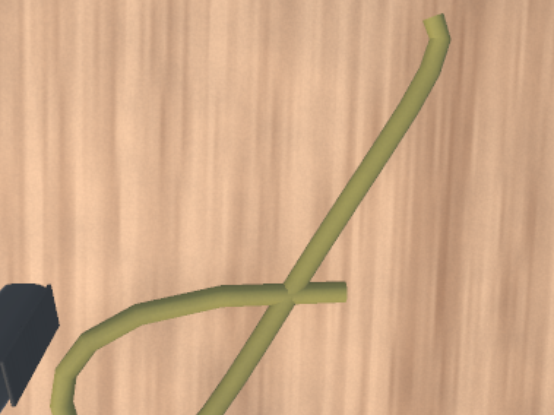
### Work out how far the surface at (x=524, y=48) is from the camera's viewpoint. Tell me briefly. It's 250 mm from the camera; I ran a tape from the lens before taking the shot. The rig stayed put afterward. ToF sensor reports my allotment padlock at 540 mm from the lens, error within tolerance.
250 mm.

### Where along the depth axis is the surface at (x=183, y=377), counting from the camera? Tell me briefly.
Depth: 251 mm.

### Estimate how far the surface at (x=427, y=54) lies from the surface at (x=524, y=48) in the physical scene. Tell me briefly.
39 mm

